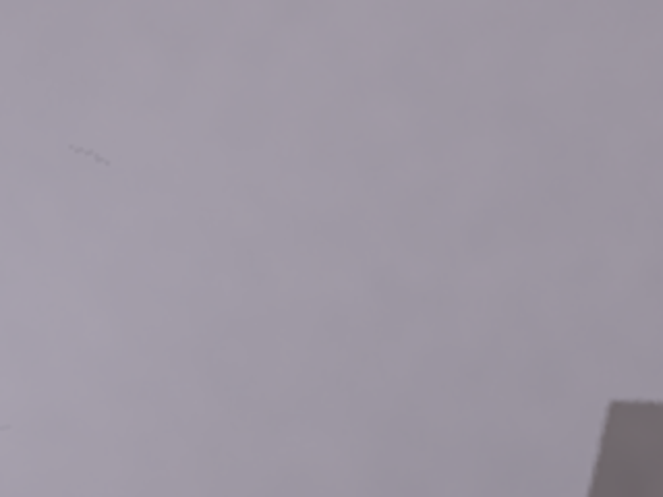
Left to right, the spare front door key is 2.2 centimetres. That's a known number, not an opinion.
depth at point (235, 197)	11.9 centimetres
